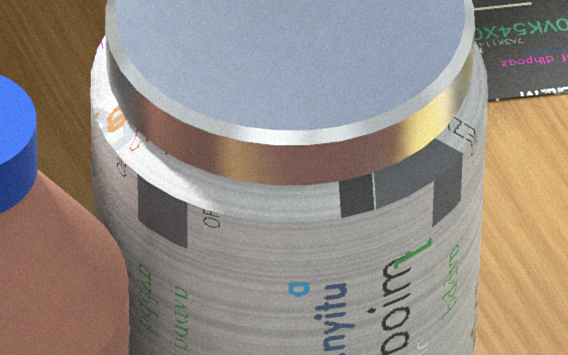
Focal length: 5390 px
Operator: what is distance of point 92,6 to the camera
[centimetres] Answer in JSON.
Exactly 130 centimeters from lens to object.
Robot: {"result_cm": 130}
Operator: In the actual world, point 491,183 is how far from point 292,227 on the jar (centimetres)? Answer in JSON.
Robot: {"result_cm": 18.8}
